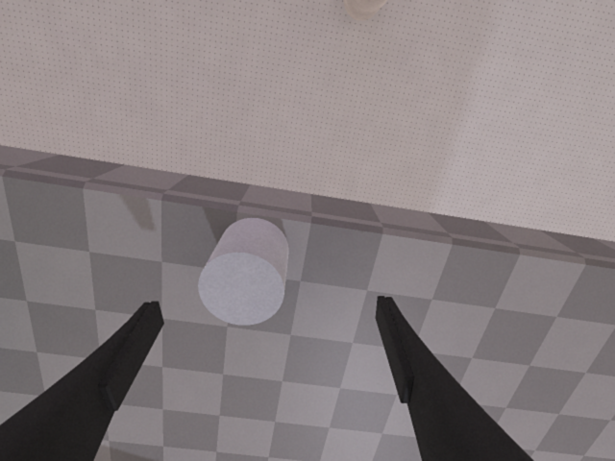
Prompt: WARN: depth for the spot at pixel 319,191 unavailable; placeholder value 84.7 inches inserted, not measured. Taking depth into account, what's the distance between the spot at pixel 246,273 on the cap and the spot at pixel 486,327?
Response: 3.9 inches.

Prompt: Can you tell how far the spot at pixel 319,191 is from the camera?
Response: 38.7 inches.

